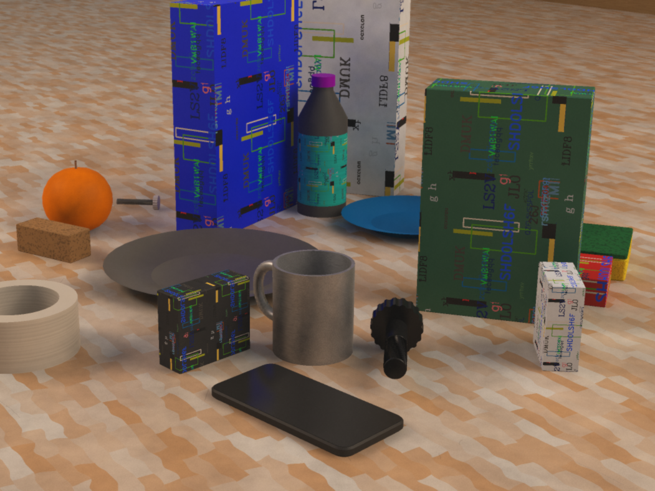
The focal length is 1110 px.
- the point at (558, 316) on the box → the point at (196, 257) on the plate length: 453 mm
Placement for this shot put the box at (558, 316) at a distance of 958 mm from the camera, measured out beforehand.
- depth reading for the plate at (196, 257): 1245 mm
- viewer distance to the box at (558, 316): 958 mm
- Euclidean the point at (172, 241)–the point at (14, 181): 408 mm
